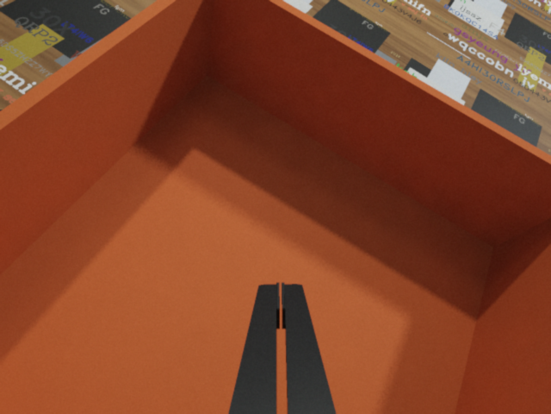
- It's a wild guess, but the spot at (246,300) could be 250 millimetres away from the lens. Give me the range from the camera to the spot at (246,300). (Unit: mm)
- Roughly 221 millimetres
